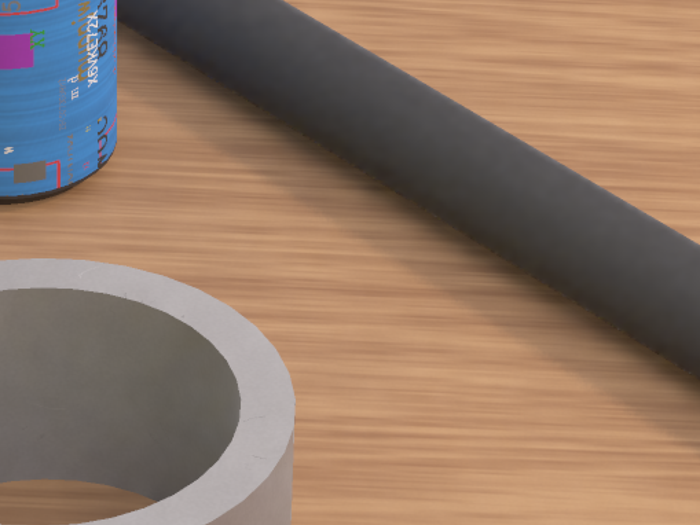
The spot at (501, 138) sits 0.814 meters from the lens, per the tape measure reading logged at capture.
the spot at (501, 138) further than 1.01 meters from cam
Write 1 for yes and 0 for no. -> 0
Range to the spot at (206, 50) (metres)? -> Around 0.862 meters.
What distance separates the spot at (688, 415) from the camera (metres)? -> Around 0.773 meters.
